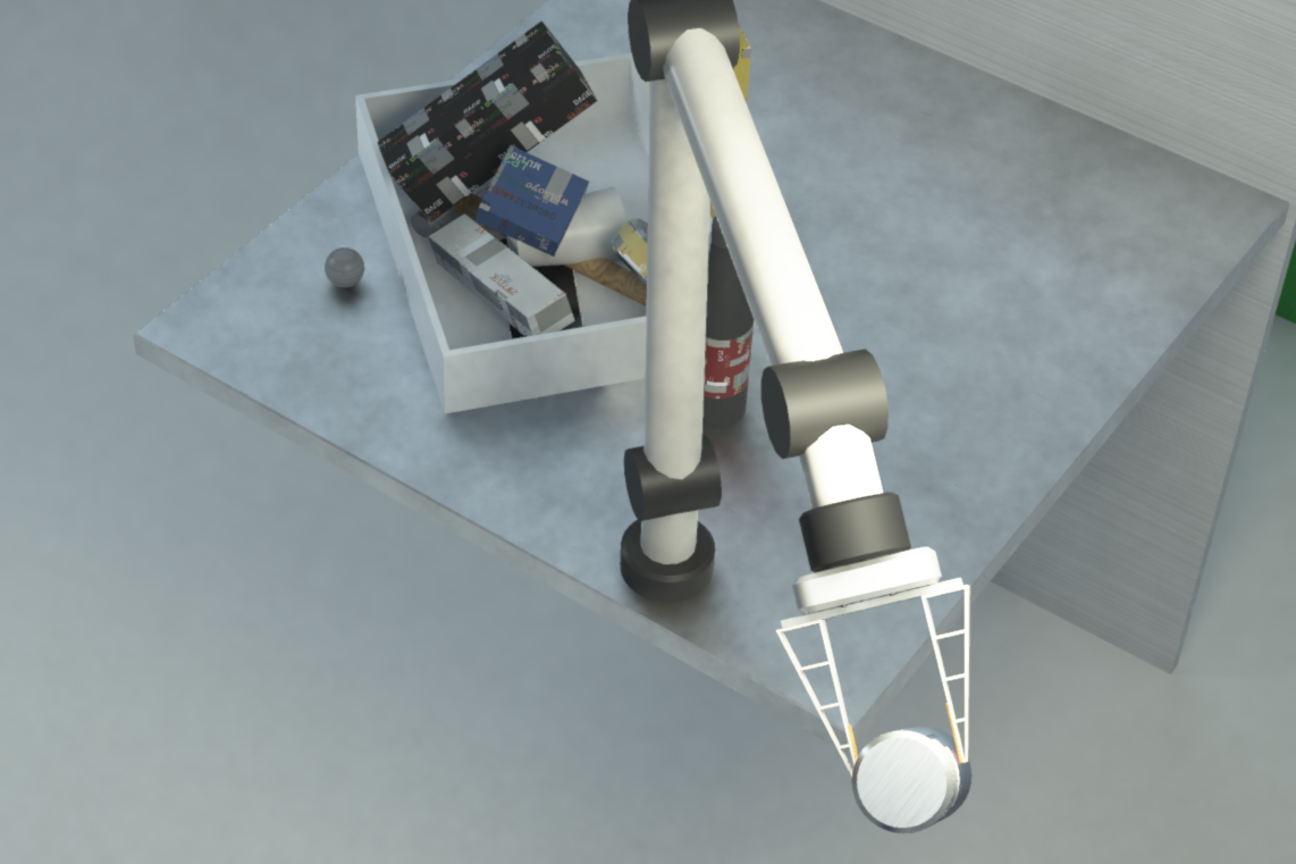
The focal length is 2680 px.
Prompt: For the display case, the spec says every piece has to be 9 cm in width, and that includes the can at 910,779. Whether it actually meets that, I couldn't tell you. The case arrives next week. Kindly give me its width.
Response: 7 cm

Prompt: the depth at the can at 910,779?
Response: 173 cm

